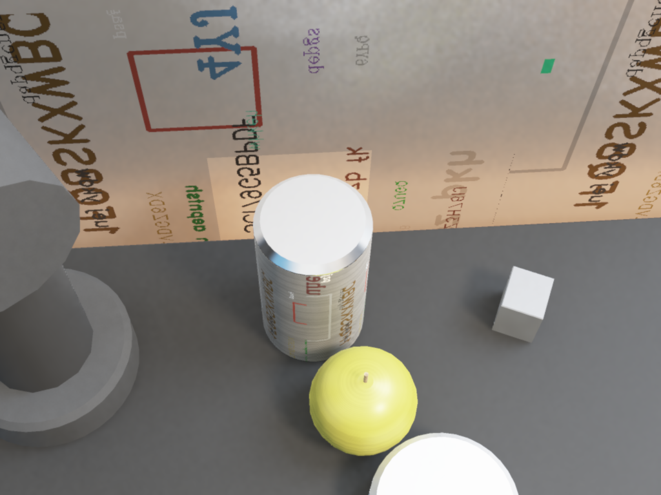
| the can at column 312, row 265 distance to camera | 48.2 cm. |
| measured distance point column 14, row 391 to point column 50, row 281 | 10.4 cm. |
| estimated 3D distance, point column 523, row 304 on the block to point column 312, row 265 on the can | 15.9 cm. |
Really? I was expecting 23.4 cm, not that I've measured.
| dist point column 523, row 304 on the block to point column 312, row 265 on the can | 15.9 cm. |
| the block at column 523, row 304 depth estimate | 57 cm. |
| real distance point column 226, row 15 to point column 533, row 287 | 25.2 cm. |
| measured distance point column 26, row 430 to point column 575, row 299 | 35.9 cm. |
